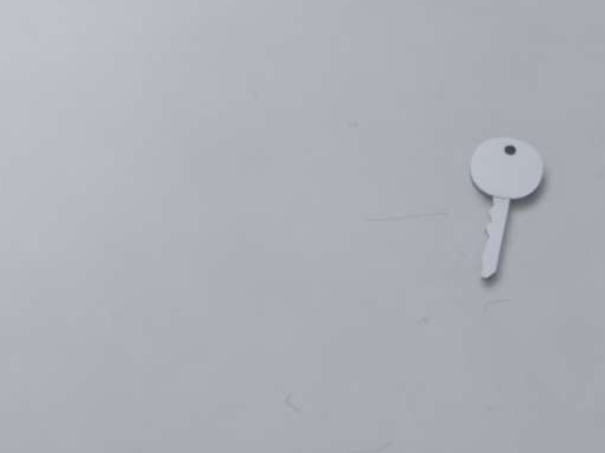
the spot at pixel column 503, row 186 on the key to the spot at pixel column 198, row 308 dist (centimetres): 10.8
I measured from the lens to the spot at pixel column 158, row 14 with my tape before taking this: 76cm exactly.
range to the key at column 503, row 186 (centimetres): 72.2
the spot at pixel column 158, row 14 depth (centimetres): 76
